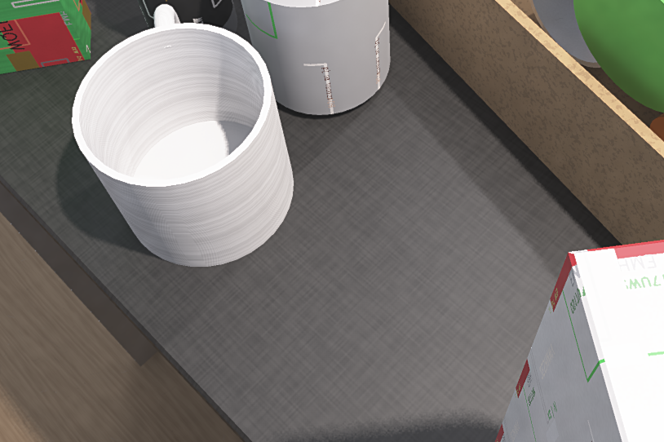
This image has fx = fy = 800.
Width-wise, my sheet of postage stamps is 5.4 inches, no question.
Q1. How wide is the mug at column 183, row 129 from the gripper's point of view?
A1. roughly 3.3 inches

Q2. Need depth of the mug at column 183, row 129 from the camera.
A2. roughly 16.9 inches

